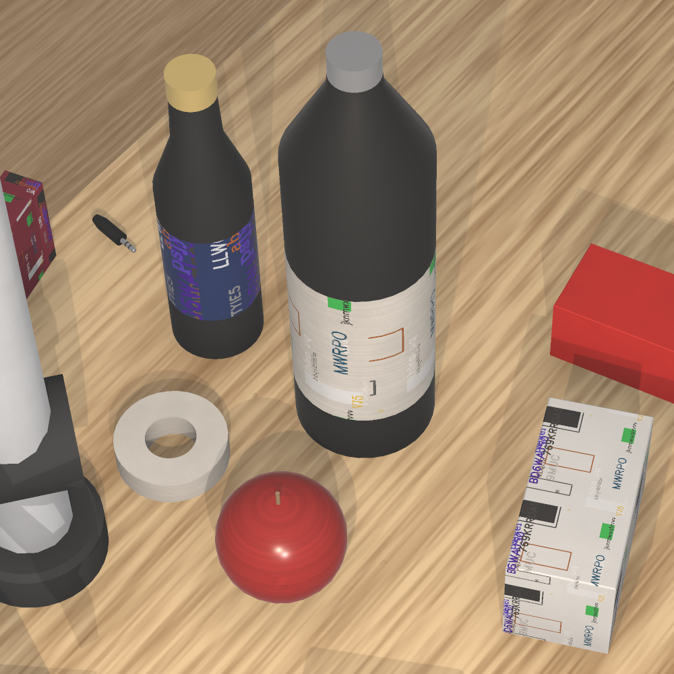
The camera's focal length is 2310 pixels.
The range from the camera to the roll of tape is 1.41 m.
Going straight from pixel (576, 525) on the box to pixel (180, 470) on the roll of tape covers 0.25 m.
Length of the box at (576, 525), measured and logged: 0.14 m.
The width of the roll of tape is 0.07 m.
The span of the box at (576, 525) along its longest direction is 0.14 m.
